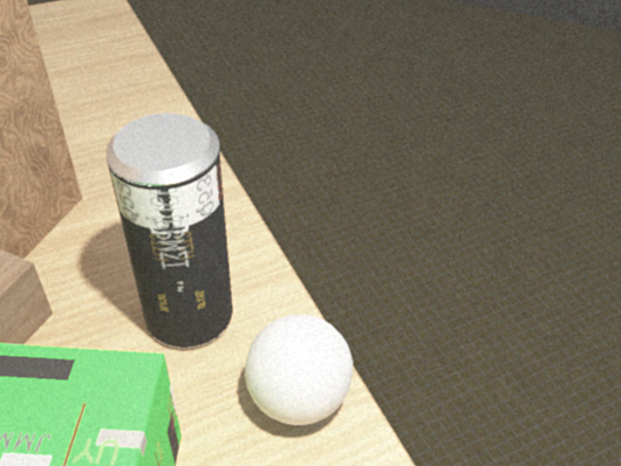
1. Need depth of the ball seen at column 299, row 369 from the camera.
About 0.327 m
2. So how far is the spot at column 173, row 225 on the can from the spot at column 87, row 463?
About 0.112 m
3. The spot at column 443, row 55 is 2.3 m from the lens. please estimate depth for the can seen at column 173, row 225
About 0.305 m
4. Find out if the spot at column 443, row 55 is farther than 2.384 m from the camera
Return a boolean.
False
